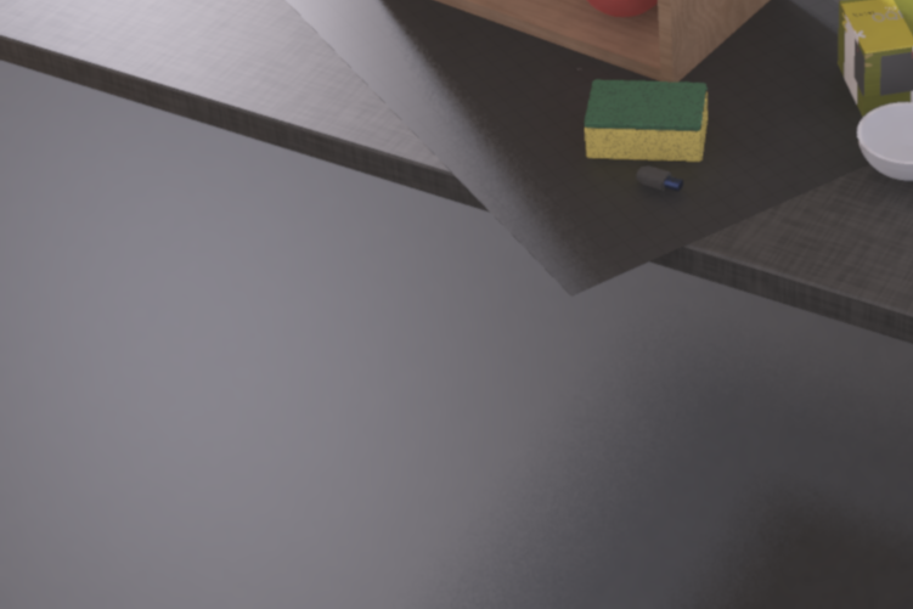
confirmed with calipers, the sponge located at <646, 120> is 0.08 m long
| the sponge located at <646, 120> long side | 0.08 m |
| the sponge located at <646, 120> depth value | 1.4 m |
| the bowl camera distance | 1.41 m |
